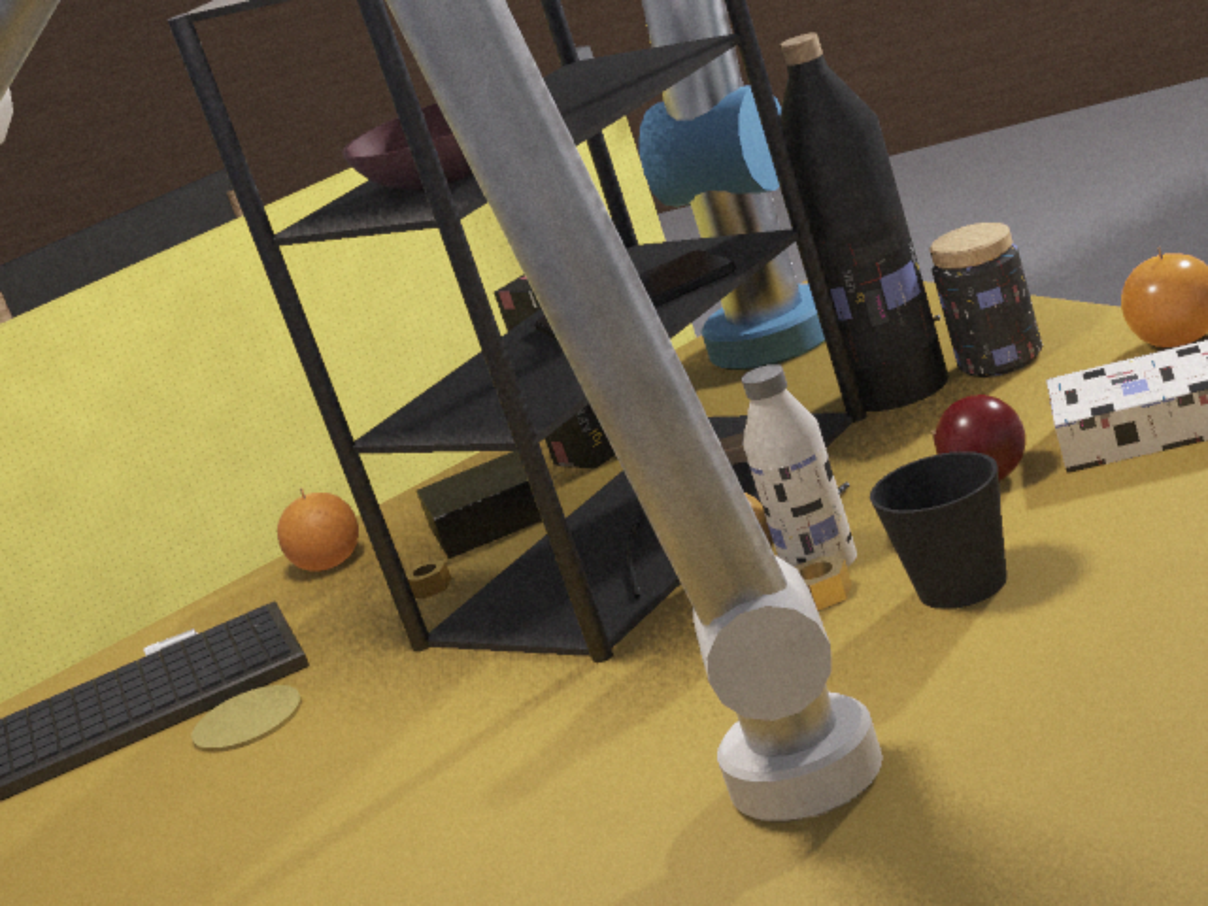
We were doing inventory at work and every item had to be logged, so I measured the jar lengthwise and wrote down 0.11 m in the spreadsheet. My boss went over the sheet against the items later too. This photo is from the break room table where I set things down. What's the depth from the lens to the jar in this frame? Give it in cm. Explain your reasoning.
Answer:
Actual size: about 11.0 cm, as given
Edges: (966, 228), (1003, 372)
Apparent size = sqrt((1003 - 966)^2 + (372 - 228)^2) = 149 px
Focal length: about 2140 px
Depth = focal length * actual size / apparent size = 2140 * 11.0 / 149 = 158.0 cm
